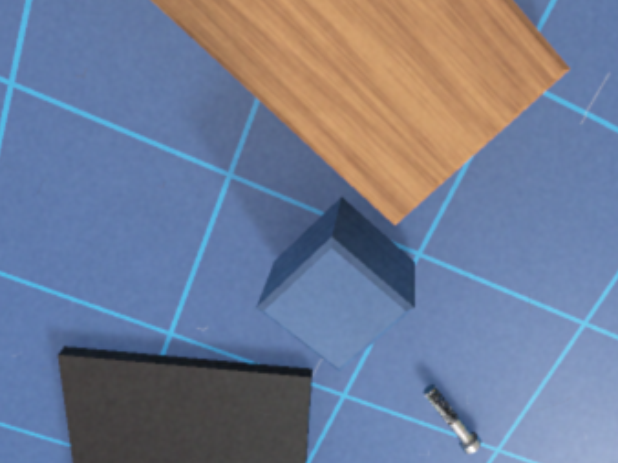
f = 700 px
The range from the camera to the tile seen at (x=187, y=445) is 20.9 centimetres.
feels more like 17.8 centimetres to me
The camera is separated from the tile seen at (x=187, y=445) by 20.9 centimetres.
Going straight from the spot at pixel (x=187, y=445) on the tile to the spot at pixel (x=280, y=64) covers 12.5 centimetres.
